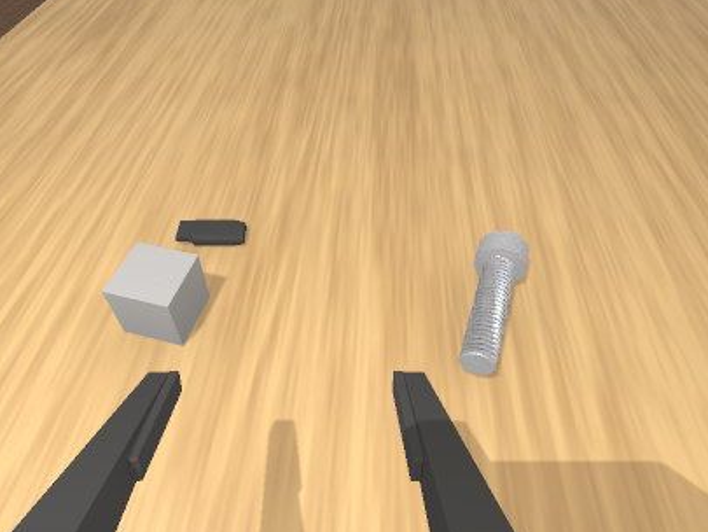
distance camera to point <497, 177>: 310 mm
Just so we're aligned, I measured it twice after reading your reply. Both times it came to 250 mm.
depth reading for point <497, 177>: 250 mm
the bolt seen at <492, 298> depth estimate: 176 mm
